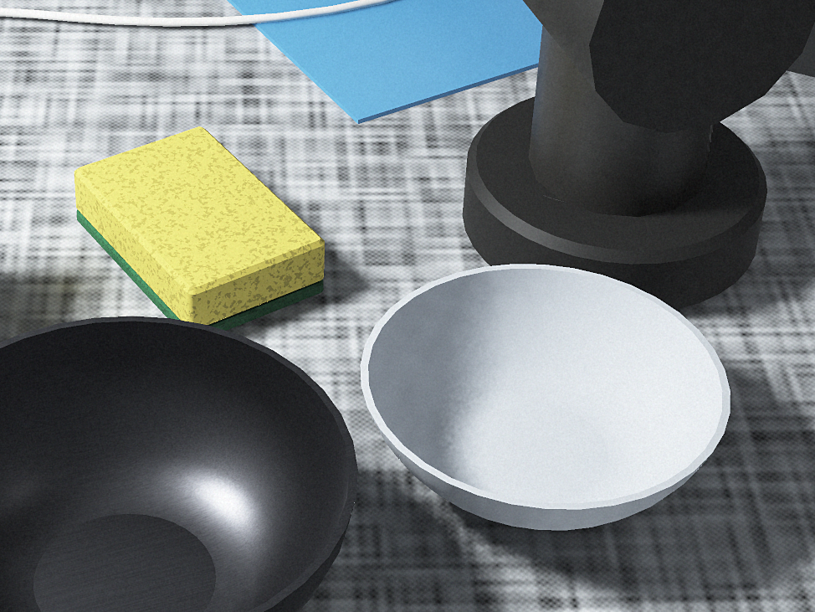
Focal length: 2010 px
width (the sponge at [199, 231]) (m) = 0.073
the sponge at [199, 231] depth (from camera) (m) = 0.856
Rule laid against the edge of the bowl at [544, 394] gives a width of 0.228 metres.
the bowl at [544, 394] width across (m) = 0.228
